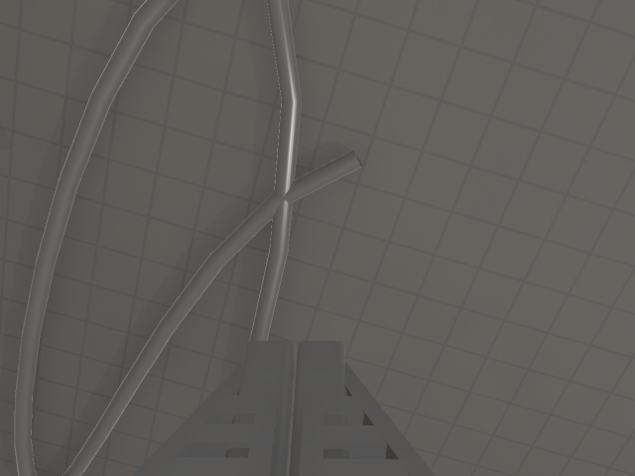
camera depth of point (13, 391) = 0.179 metres
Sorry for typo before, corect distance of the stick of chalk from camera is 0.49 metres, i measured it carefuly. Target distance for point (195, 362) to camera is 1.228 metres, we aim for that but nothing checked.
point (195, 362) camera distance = 0.17 metres
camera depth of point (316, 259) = 0.154 metres
